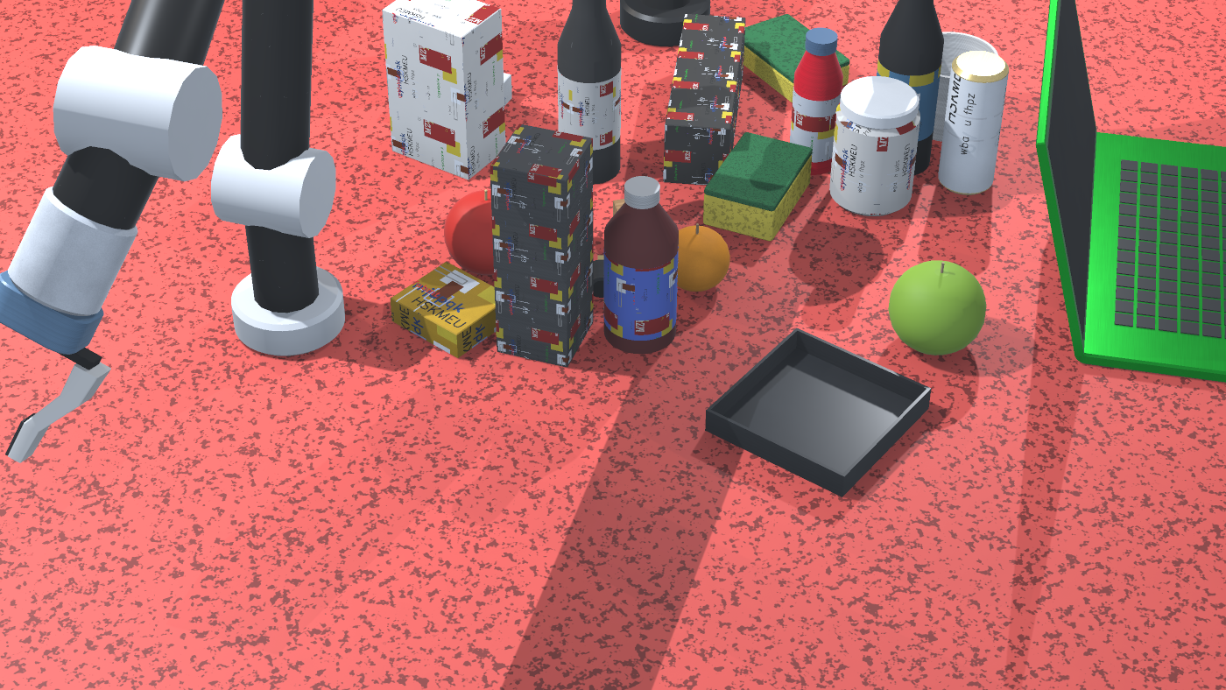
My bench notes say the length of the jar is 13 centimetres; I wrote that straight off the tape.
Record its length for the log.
13 centimetres

